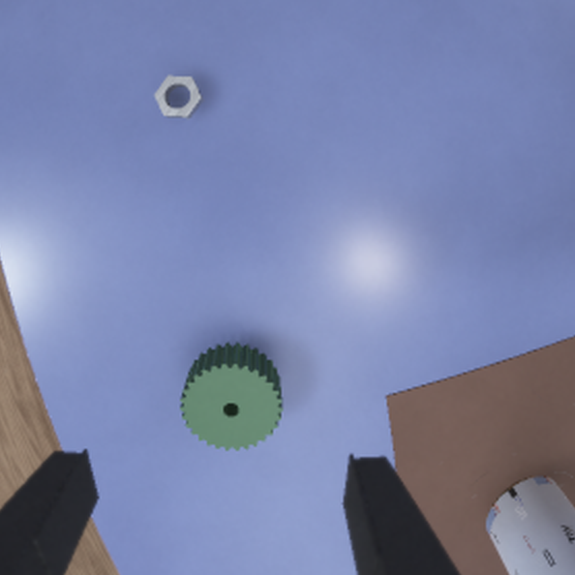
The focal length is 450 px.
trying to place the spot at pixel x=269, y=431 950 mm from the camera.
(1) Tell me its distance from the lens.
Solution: 185 mm
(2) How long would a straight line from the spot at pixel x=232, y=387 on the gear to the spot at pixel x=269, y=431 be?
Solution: 27 mm
